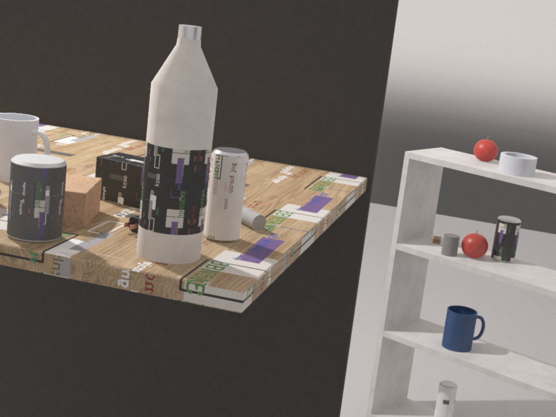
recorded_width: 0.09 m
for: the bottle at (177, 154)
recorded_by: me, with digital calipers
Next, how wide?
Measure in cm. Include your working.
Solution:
True size: about 9.0 cm (given)
No estimate is needed, so the answer is 9.0 cm.
